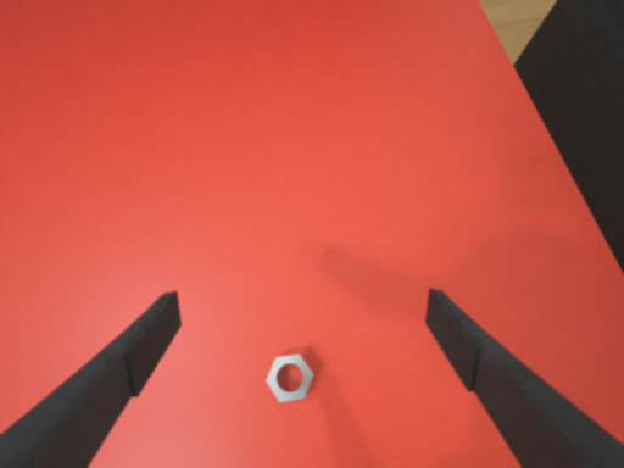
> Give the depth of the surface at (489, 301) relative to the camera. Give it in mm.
about 245 millimetres
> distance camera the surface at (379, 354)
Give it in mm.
about 230 millimetres
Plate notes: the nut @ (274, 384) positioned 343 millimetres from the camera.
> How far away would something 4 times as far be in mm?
1372 millimetres
